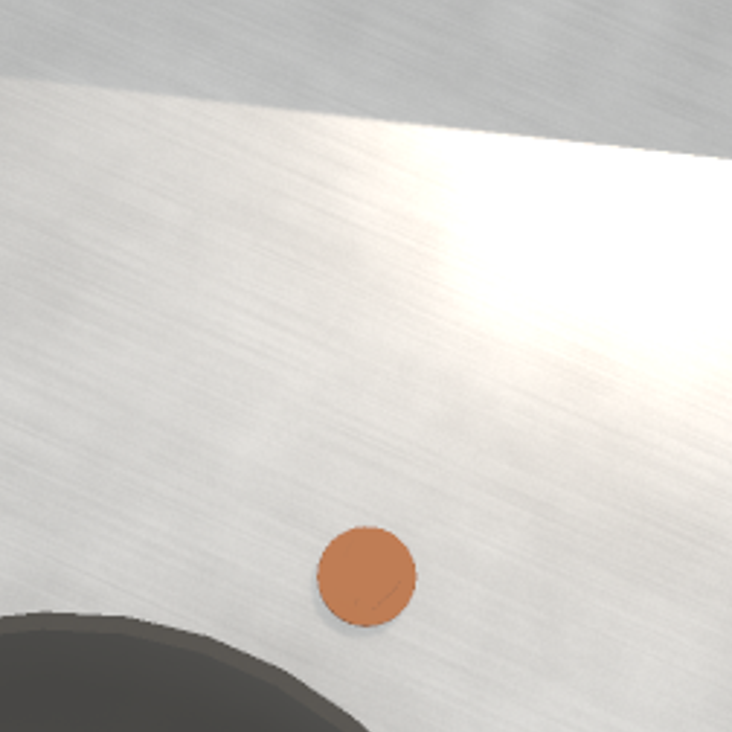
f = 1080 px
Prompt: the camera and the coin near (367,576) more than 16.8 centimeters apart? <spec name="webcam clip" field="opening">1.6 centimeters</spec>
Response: yes

